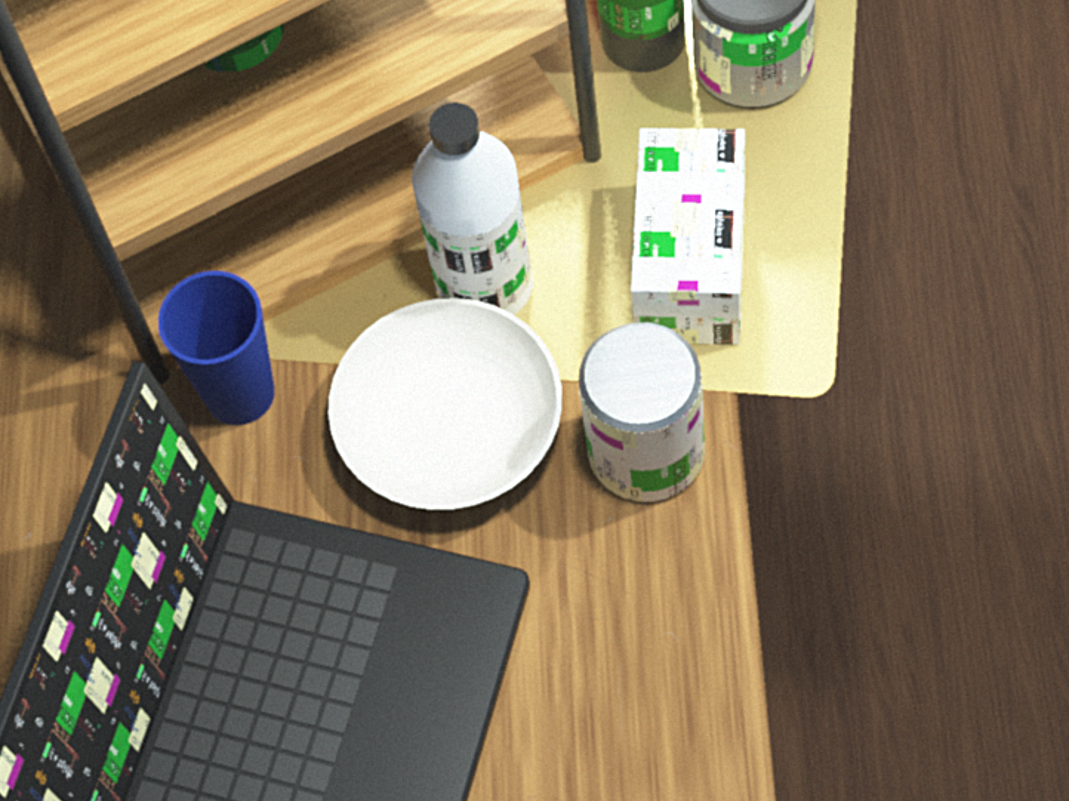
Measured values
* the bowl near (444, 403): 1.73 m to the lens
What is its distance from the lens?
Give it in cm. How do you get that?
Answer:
Distance from the camera = 173.0 cm (given)
Answer: 173.0 cm
